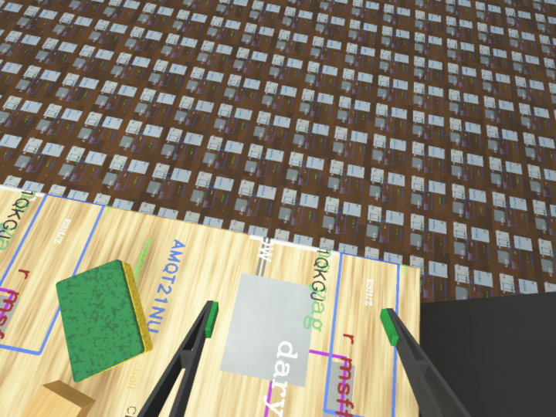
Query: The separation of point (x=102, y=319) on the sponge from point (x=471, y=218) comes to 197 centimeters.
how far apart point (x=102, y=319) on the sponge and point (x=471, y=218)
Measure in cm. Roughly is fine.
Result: 197 centimeters
